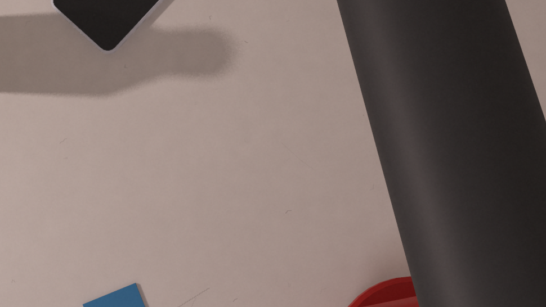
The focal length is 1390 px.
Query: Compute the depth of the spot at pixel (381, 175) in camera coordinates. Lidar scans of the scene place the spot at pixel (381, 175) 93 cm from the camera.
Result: 93 cm
